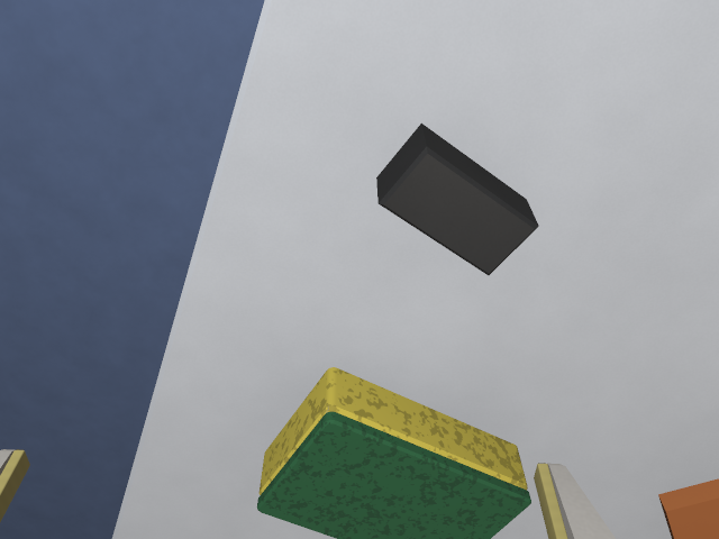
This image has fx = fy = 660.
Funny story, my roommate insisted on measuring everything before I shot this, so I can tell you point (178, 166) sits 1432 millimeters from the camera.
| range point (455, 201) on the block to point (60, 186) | 1382 millimeters |
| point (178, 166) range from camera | 1432 millimeters |
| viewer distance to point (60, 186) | 1458 millimeters |
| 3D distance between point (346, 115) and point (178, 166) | 1222 millimeters |
